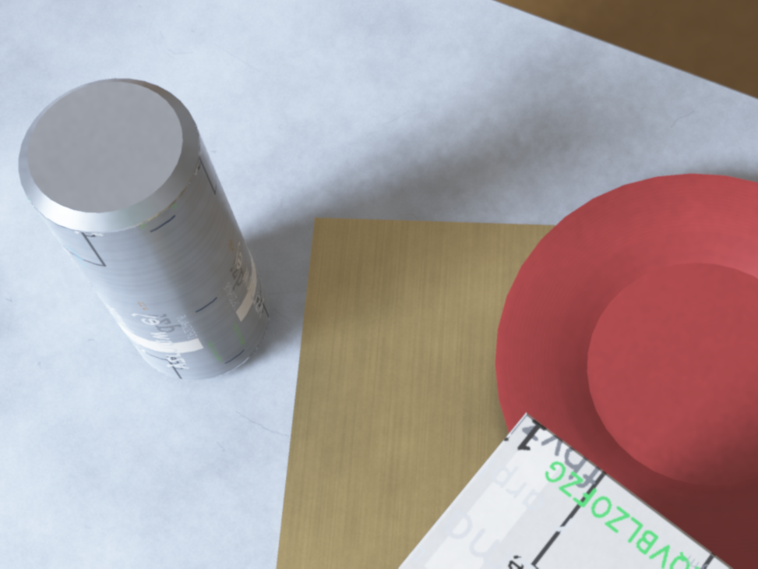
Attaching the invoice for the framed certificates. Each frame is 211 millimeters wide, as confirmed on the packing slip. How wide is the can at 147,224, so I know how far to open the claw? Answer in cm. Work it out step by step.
Depth ≈ 39.2 cm
Edges: (85, 277), (219, 180)
Size in the image = √((219 - 85)² + (277 - 180)²) = 165 px
Focal length ≈ 1240 px
Physical size = depth · size in the image / focal length = 39.2 · 165 / 1240 = 5.2 cm
